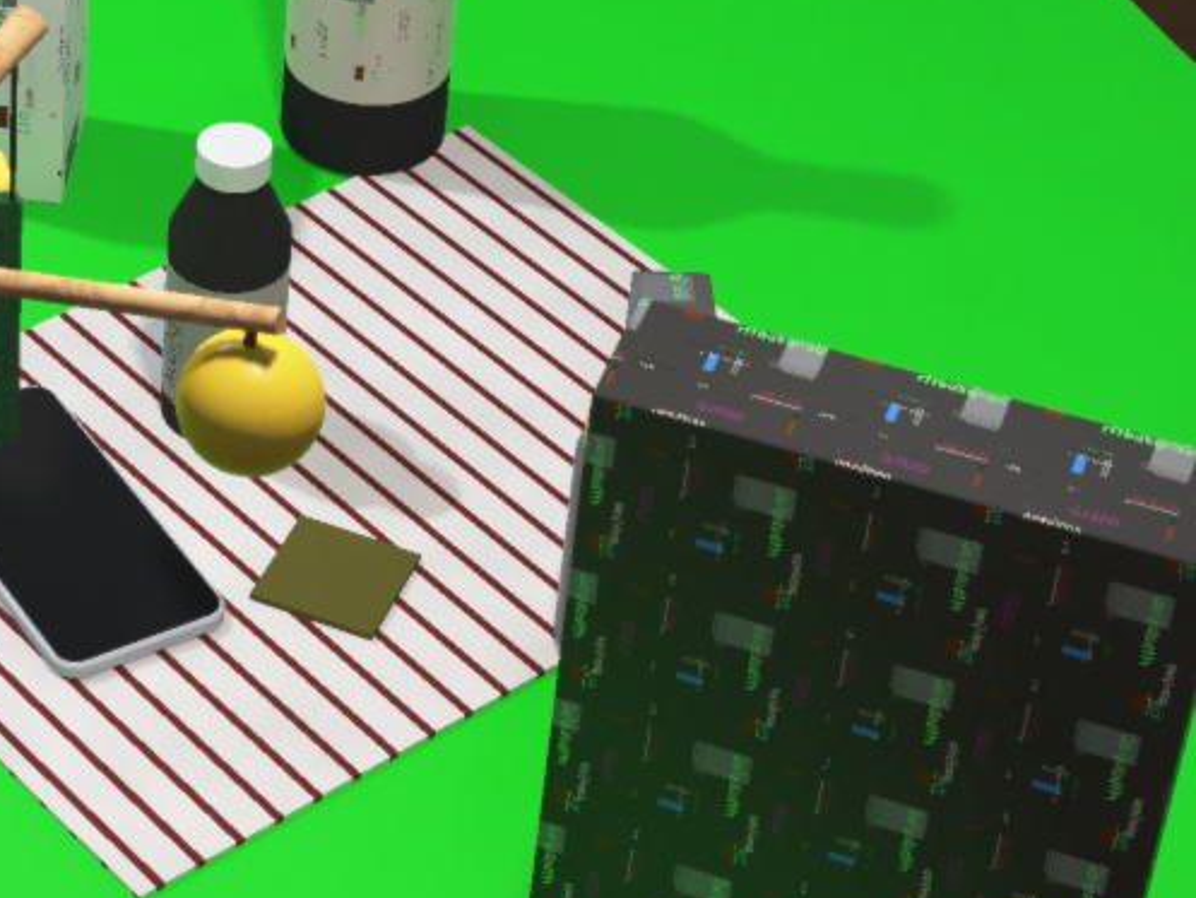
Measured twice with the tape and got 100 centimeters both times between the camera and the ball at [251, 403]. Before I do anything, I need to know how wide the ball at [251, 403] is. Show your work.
Depth = 100.0 cm, as given
Opposite edges: (176, 403), (323, 403)
Apparent size = 323 - 176 = 147 px
Focal length ≈ 4070 px
Physical size = depth * apparent size / focal length = 100.0 * 147 / 4070 = 3.6 cm
